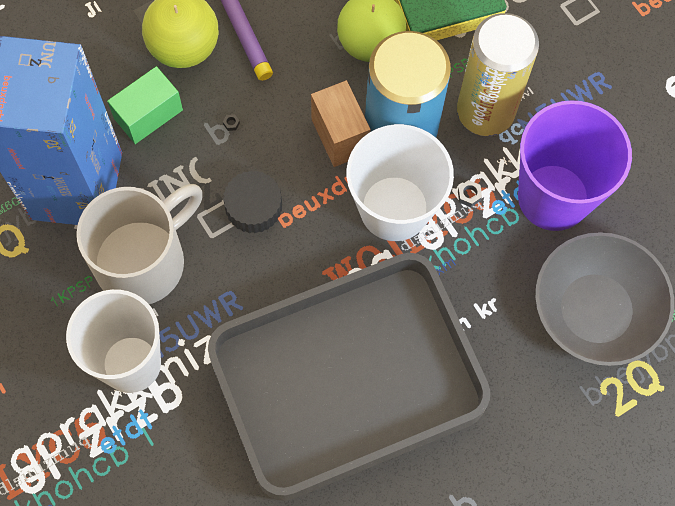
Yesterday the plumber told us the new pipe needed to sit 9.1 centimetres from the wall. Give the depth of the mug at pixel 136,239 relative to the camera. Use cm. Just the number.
107.2

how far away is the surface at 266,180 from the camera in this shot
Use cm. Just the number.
107.2

